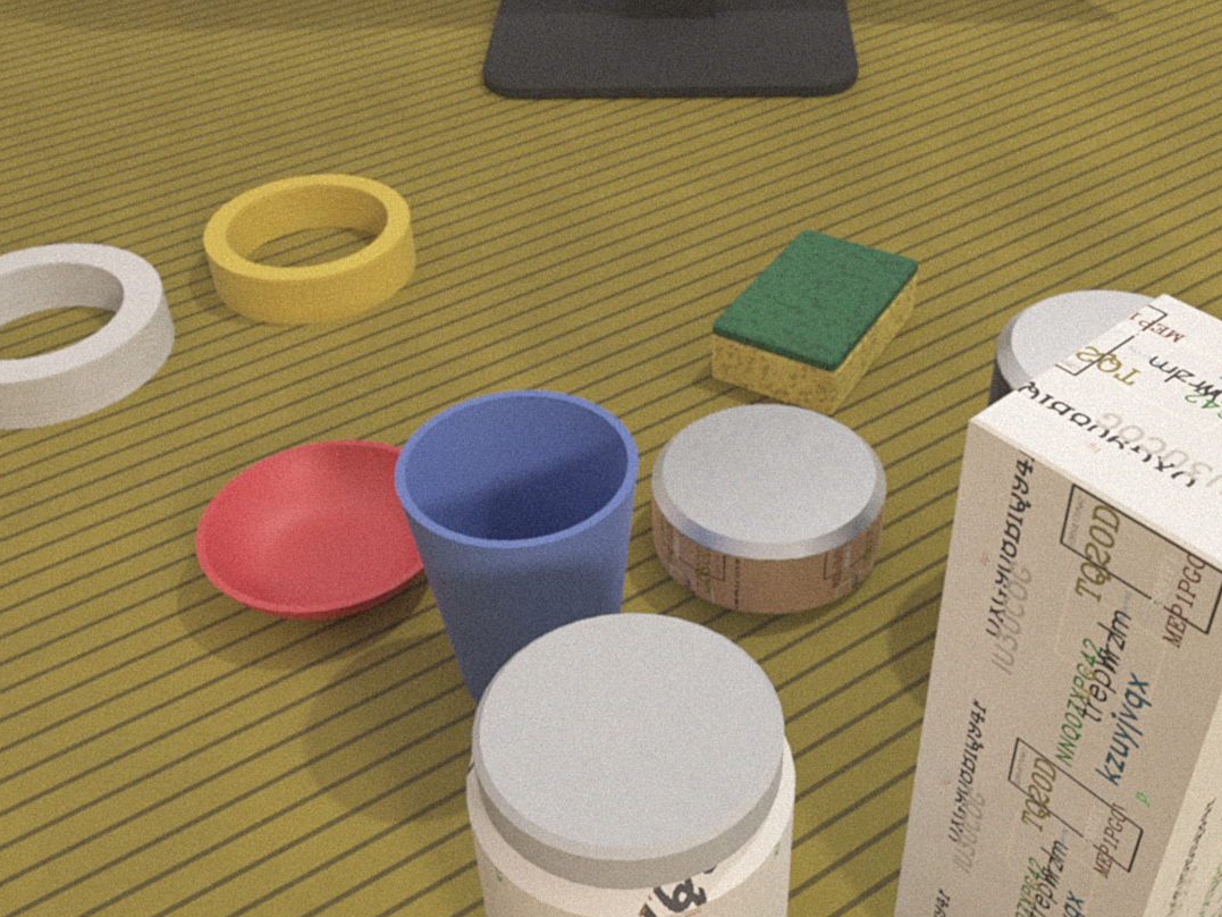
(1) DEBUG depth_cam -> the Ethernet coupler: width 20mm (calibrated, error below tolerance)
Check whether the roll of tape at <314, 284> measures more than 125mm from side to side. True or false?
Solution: false
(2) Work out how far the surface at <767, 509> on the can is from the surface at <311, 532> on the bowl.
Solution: approx 175mm
